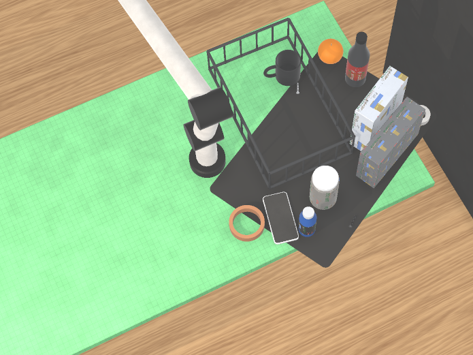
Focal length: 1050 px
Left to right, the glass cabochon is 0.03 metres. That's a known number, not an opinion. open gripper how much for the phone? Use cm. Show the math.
Depth ≈ 281.9 cm
Opposite edges: (269, 221), (292, 214)
Size in the image = sqrt((292 - 269)^2 + (221 - 214)^2) = 24 px
True size = depth * size in the image / focal length = 281.9 * 24 / 1050 = 6.4 cm
